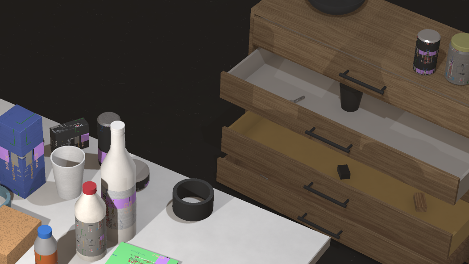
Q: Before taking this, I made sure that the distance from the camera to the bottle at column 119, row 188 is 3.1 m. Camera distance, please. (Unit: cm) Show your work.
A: Depth = 310.0 cm (given)
There's nothing to calculate: the depth is 310.0 cm.
